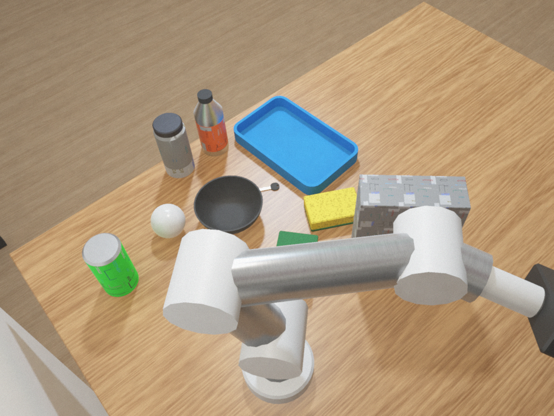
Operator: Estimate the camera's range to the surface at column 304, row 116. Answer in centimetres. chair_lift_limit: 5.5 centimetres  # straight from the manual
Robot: Looks like 117.8 centimetres.
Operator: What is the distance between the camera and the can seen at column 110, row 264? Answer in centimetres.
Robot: I'd say 86.4 centimetres.
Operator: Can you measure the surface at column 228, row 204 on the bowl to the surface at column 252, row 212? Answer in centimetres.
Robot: roughly 5.7 centimetres
